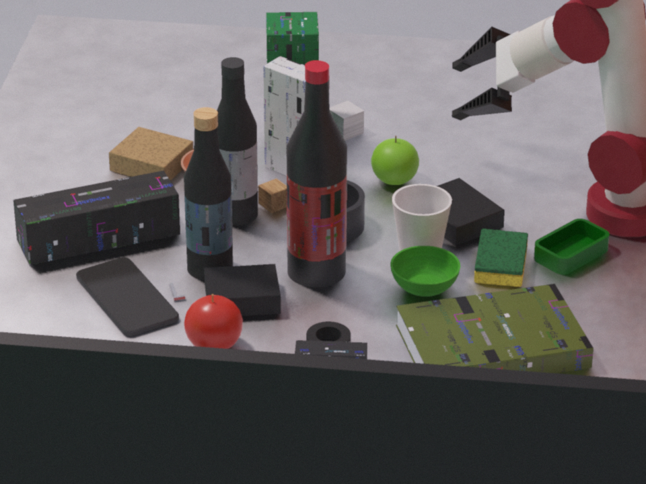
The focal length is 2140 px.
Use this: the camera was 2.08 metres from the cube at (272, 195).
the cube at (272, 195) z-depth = 2.08 metres.
